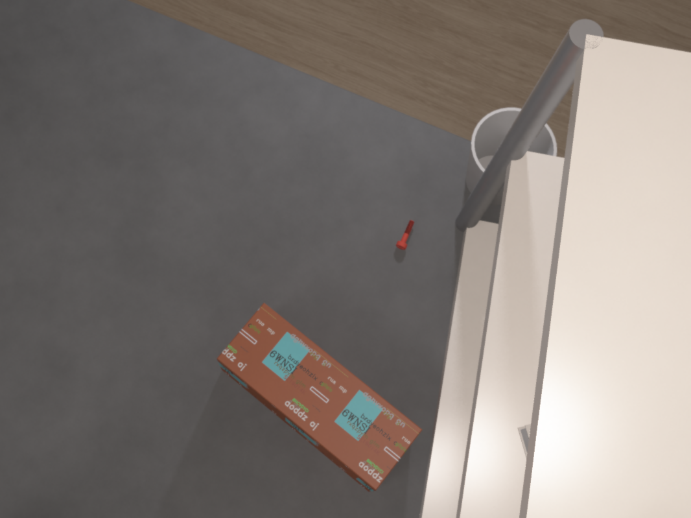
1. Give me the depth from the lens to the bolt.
91.1cm.
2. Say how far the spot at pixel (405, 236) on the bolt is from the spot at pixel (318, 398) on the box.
21.1cm.
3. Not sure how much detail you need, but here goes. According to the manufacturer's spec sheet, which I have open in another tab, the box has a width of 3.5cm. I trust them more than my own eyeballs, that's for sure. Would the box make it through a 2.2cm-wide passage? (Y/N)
N.
